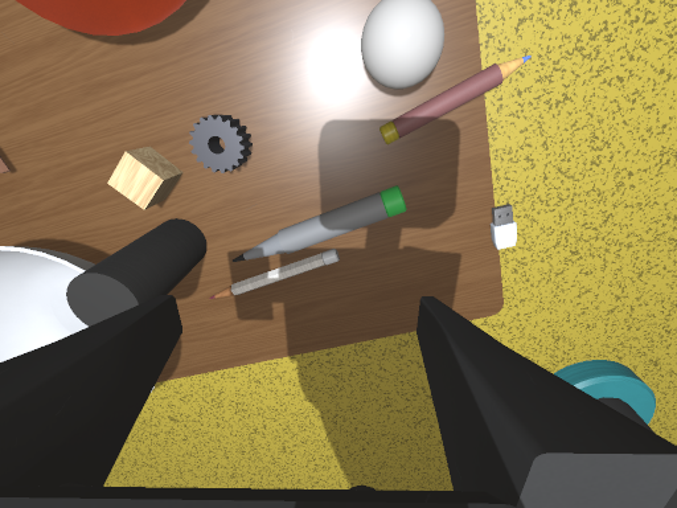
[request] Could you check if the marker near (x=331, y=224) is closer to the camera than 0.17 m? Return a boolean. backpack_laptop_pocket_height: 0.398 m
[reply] false
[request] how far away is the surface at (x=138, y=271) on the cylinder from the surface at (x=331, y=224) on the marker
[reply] Close to 0.115 m.
